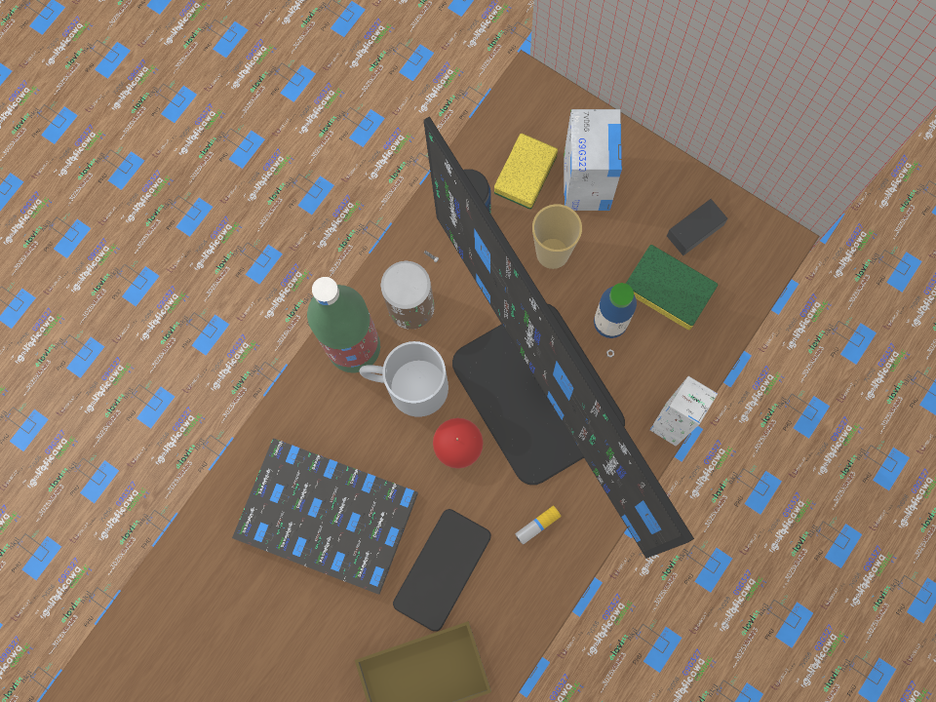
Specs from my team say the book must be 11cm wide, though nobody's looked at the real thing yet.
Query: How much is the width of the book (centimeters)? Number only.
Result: 14
